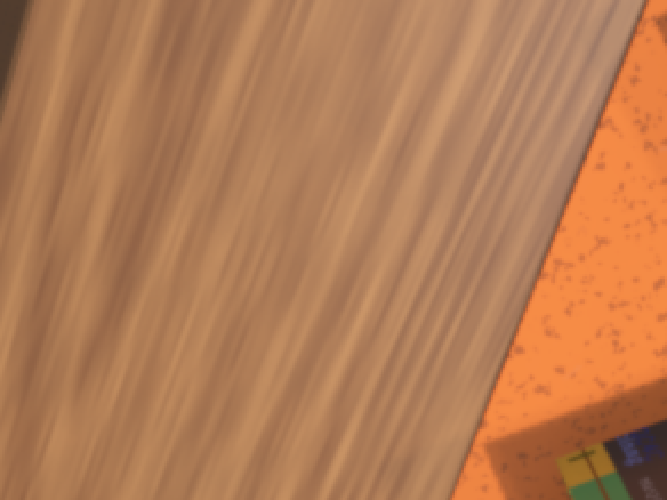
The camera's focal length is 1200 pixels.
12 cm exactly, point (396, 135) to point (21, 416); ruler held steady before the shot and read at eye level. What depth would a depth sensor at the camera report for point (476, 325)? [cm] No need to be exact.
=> approximately 30 cm
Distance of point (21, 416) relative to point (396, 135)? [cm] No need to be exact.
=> 12 cm
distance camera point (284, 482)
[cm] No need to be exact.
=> approximately 32 cm
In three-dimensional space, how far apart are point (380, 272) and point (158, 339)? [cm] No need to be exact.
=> approximately 6 cm
